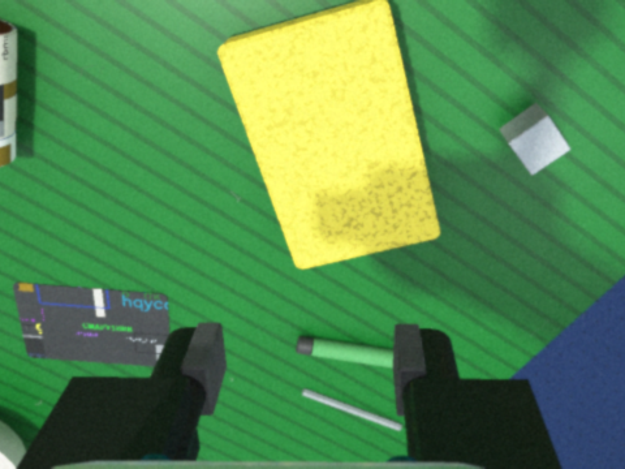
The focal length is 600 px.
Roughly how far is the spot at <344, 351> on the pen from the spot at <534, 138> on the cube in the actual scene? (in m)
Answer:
~0.16 m.
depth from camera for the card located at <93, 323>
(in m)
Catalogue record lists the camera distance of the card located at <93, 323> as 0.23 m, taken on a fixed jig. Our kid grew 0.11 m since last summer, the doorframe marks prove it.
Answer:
0.23 m.
